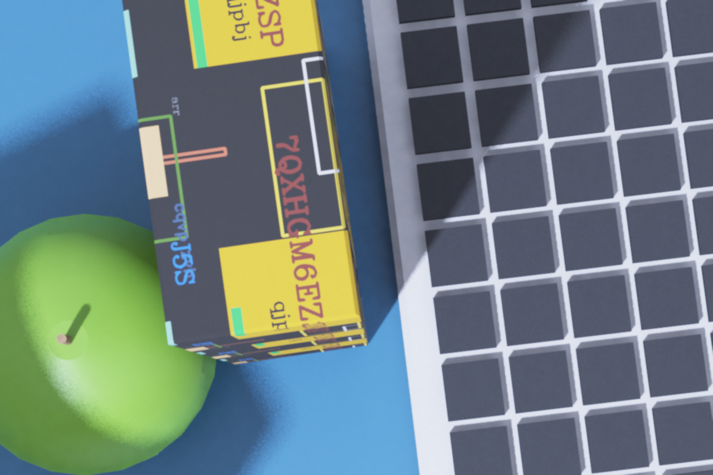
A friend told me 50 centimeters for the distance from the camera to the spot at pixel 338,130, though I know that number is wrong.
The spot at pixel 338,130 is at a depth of 57.2 centimeters.
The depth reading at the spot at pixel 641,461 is 54.6 centimeters.
